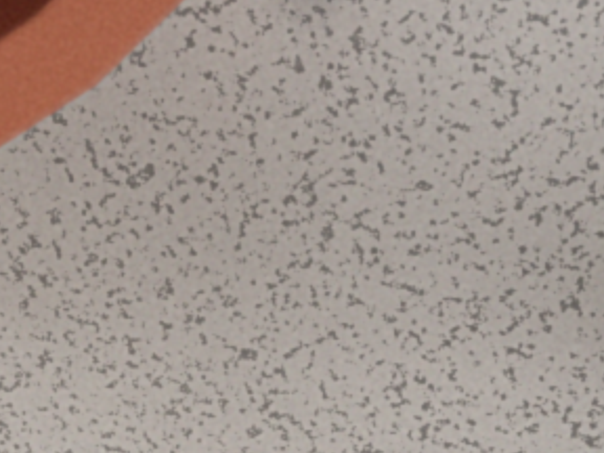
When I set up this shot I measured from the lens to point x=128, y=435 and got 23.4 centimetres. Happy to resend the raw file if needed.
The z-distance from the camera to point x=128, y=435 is 23.4 centimetres.
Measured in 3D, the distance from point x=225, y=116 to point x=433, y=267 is 4.7 centimetres.
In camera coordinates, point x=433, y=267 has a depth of 21 centimetres.
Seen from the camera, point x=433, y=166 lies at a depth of 20.2 centimetres.
